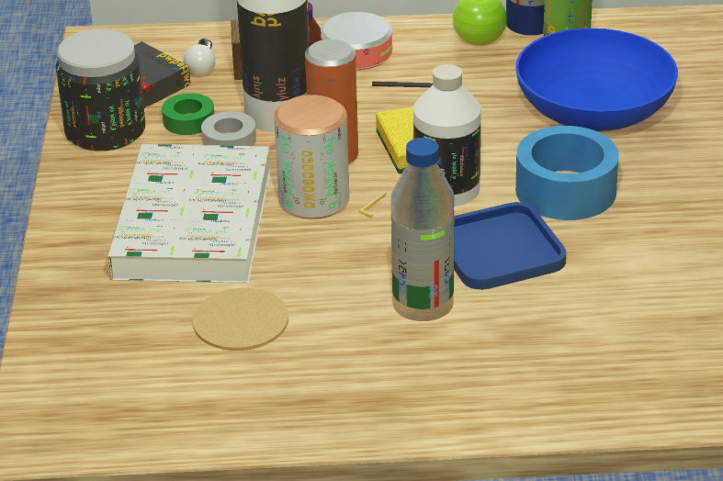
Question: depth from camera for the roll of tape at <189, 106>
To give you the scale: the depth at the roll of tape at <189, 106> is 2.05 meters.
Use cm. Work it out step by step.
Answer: Depth: about 205.0 cm (from the question)
No estimate is needed, so the answer is 205.0 cm.
